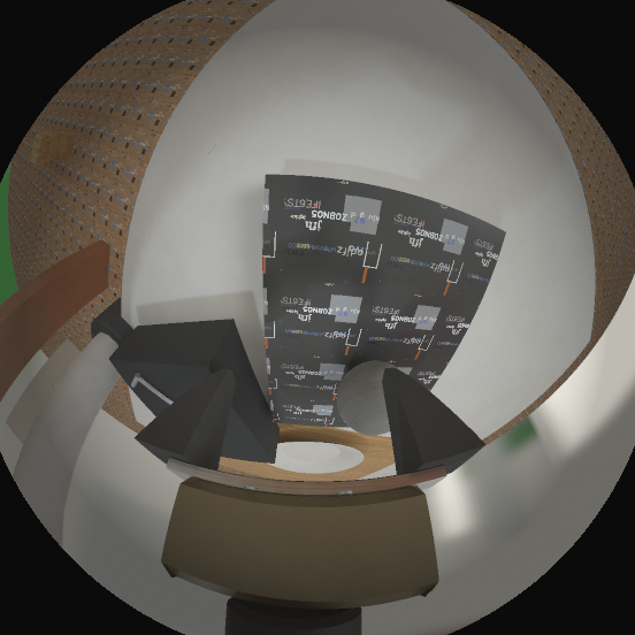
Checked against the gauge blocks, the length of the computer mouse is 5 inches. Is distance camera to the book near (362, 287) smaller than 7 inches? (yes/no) Yes.
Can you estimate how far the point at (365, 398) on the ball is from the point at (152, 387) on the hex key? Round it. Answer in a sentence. Measured in 3D, the distance from the point at (152, 387) on the hex key to the point at (365, 398) on the ball is 7 inches.
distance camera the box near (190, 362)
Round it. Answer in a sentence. The camera is separated from the box near (190, 362) by 5 inches.
